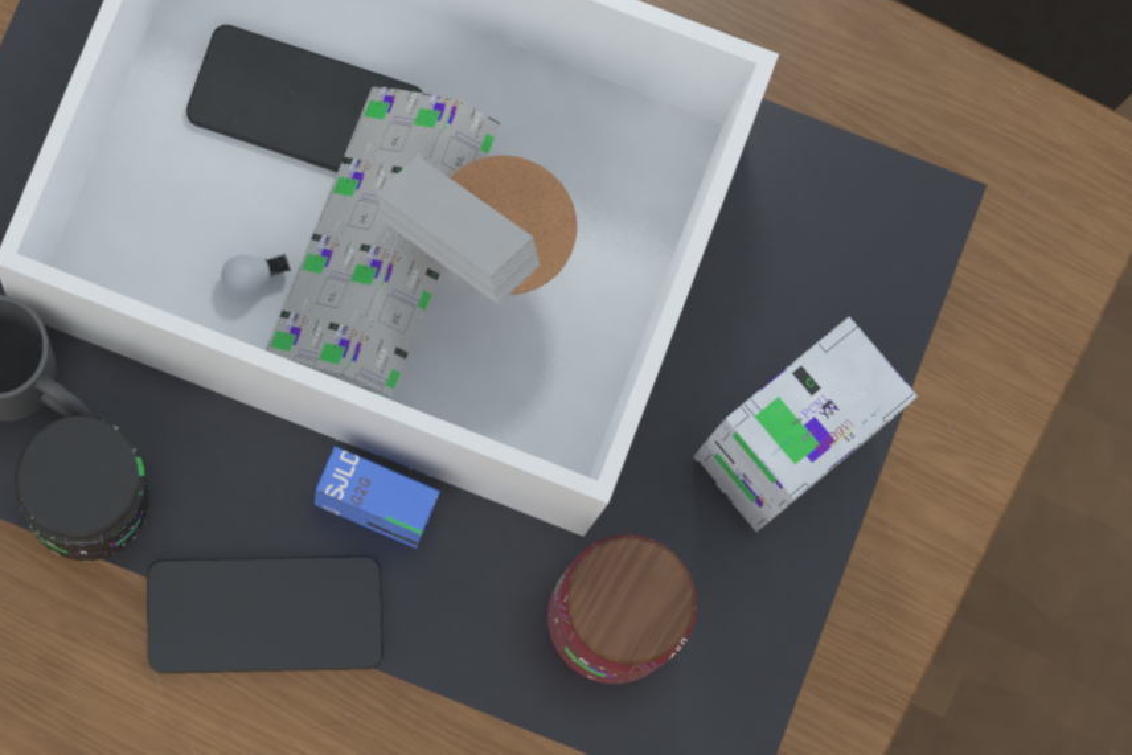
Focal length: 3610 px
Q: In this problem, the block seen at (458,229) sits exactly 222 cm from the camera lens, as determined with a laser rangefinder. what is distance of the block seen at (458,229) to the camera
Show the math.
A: Depth = 222.0 cm (your figure)
There's nothing to calculate: the depth is 222.0 cm.
